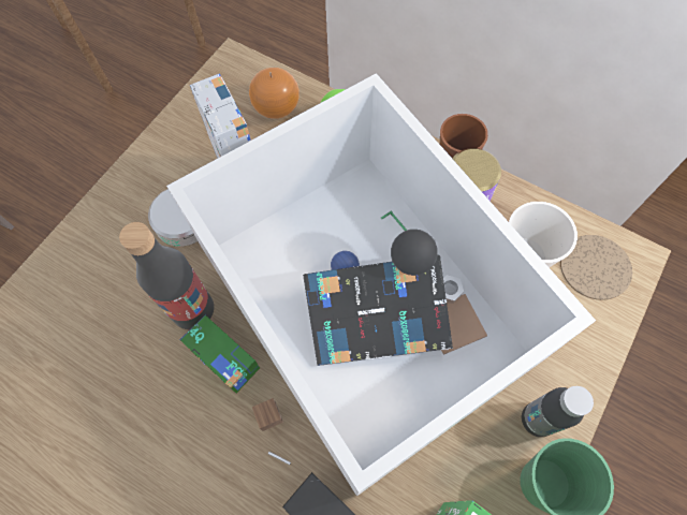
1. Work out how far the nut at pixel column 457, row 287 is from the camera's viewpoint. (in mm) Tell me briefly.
It's 765 millimetres away.
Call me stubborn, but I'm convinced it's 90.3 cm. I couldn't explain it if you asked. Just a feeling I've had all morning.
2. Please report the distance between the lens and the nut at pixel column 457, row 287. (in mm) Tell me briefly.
Somewhere near 765 millimetres.
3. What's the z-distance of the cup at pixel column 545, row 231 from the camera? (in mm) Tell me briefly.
Approximately 788 millimetres.
